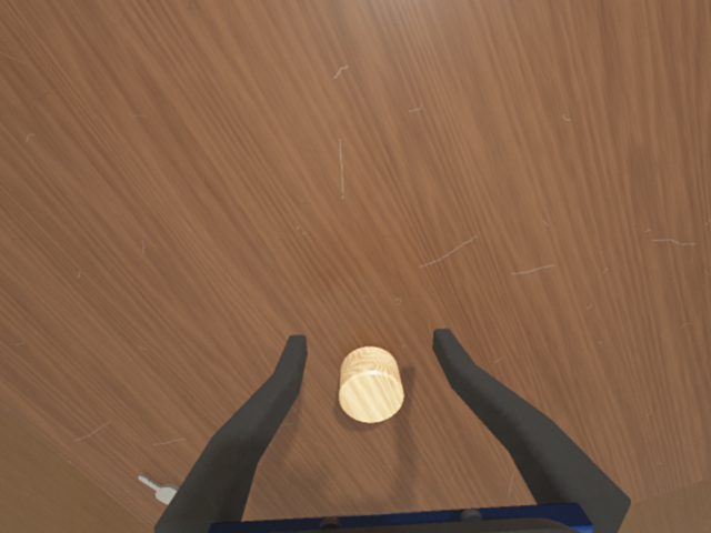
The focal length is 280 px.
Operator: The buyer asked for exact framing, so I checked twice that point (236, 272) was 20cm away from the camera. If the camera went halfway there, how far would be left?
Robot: Going by the figure you gave, it's 10cm.
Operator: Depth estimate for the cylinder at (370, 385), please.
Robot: That's 19.5cm.
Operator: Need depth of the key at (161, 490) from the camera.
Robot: It's 26.5cm away.
